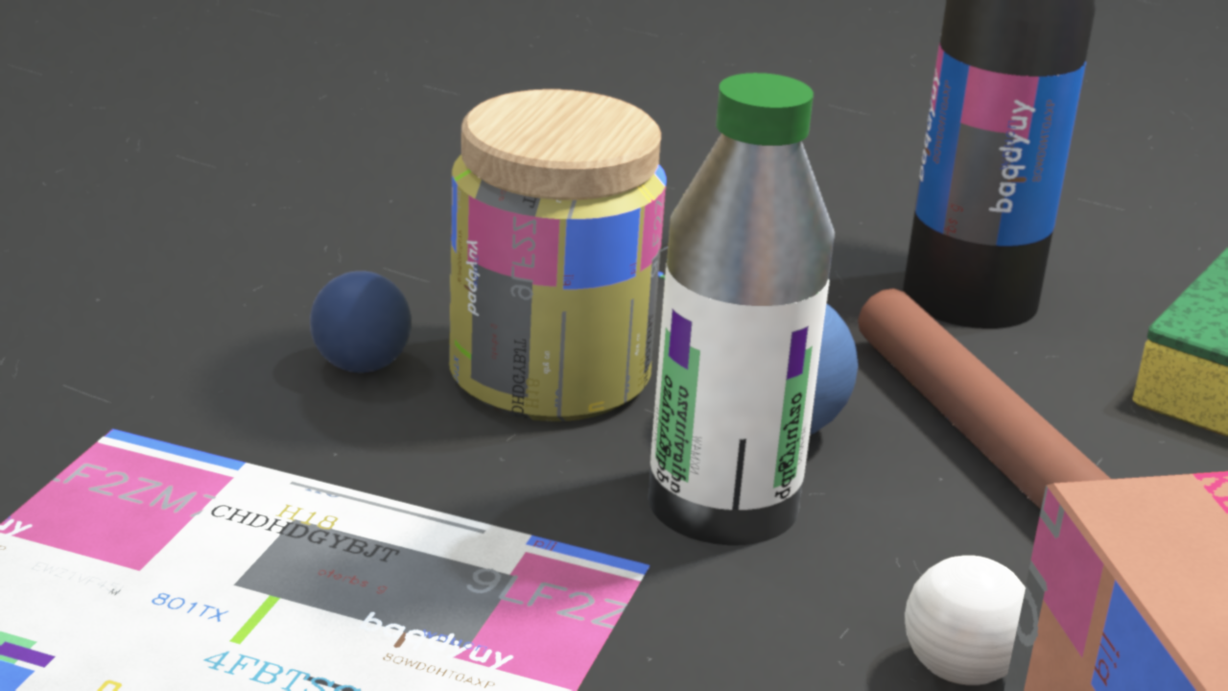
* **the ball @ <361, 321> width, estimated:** 39 millimetres
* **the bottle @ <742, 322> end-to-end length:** 163 millimetres
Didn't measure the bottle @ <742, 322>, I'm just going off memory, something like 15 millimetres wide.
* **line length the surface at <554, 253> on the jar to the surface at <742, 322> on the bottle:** 95 millimetres
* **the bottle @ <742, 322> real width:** 53 millimetres
